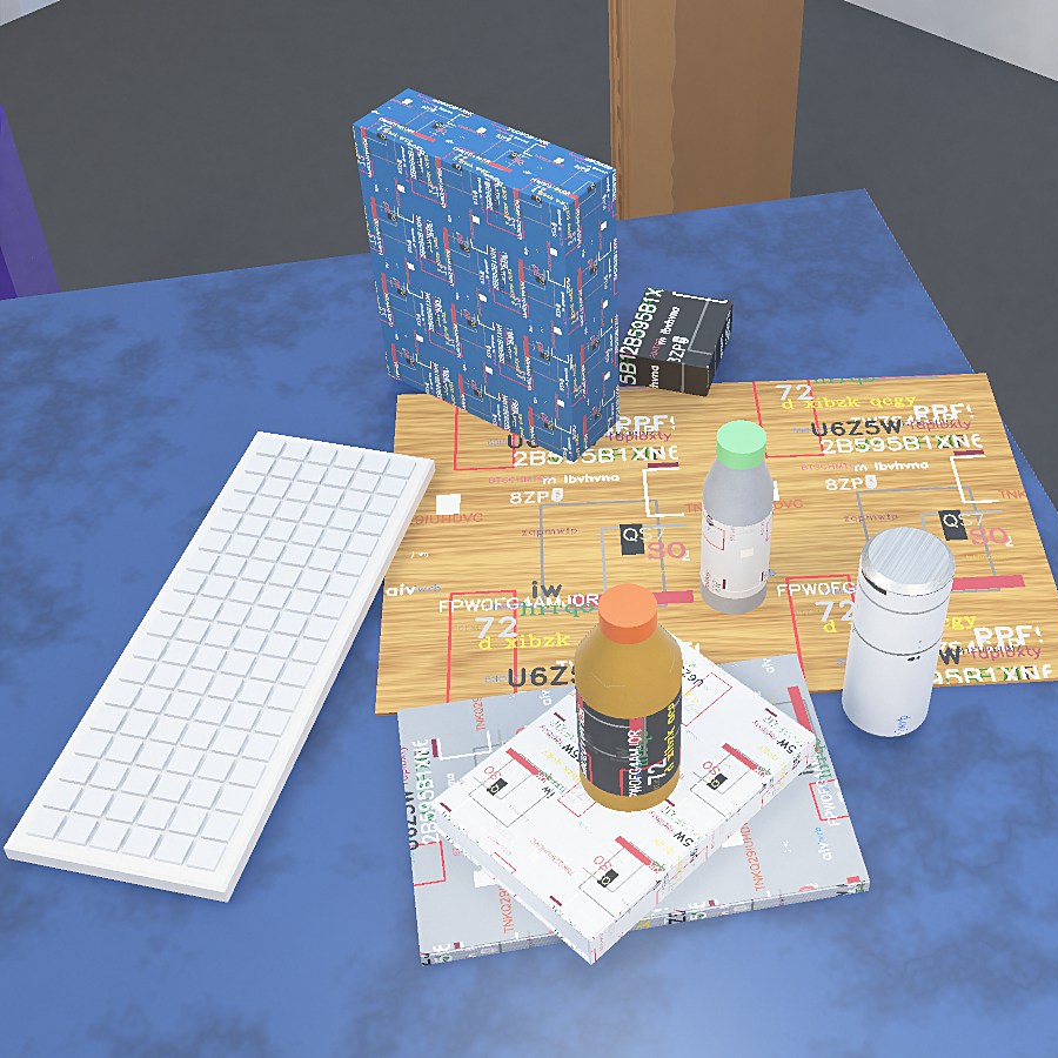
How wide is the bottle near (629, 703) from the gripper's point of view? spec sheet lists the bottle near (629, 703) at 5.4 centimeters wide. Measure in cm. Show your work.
Real span ≈ 5.4 cm, as given
So the width is 5.4 cm.
